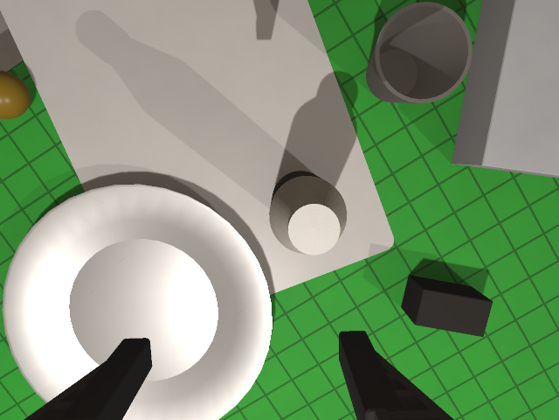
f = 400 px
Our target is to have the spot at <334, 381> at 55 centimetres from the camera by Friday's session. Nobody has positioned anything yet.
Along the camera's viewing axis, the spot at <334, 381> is 42 centimetres out.
